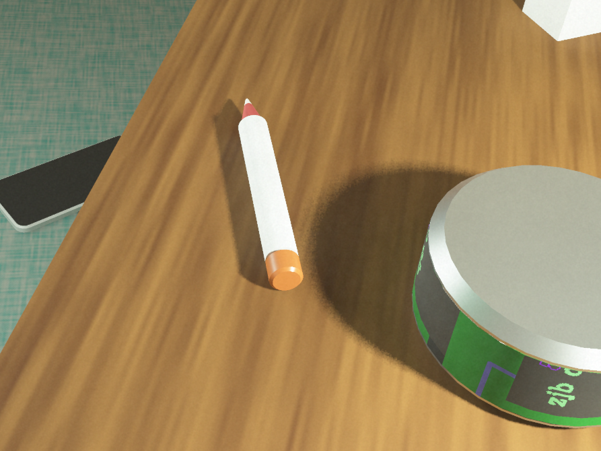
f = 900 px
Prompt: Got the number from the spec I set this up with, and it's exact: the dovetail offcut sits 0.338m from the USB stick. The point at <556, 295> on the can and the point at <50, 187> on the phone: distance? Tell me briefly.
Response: It's about 0.701m.

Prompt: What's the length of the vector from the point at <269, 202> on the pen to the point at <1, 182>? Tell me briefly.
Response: About 0.636m.

